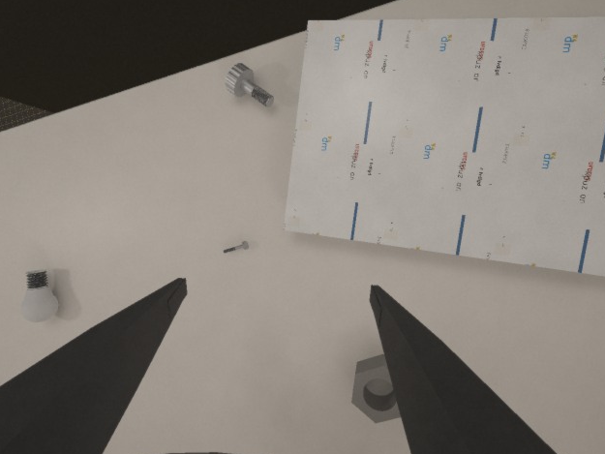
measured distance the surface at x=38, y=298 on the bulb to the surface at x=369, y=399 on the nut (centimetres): 31
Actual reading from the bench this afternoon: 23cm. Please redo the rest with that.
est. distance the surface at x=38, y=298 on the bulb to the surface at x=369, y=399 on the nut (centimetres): 23
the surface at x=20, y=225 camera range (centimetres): 24
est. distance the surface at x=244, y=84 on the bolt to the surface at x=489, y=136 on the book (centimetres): 13
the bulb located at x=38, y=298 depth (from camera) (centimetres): 22
